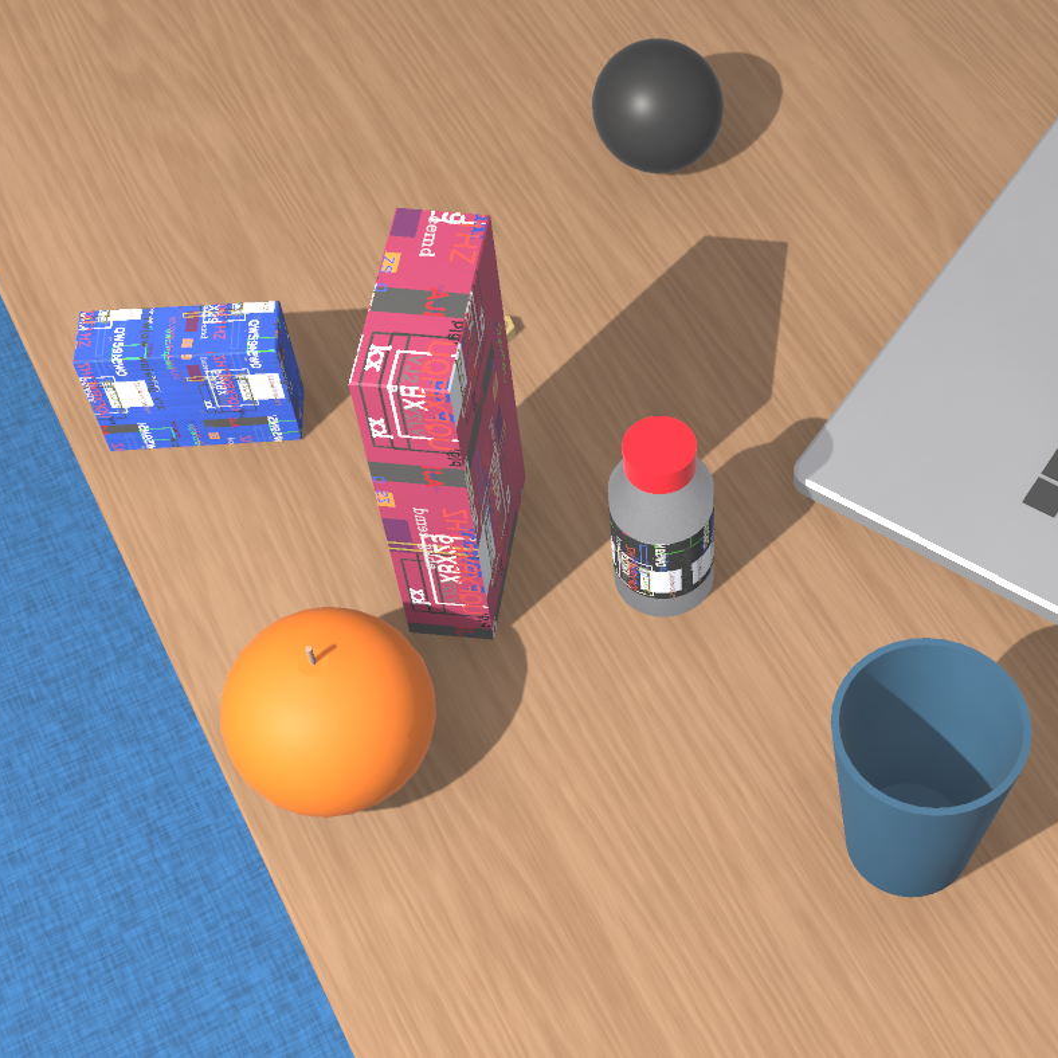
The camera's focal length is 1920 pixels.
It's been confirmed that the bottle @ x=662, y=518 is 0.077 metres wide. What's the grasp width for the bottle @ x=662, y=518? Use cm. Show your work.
True span = 7.7 cm (your figure)
So the width is 7.7 cm.
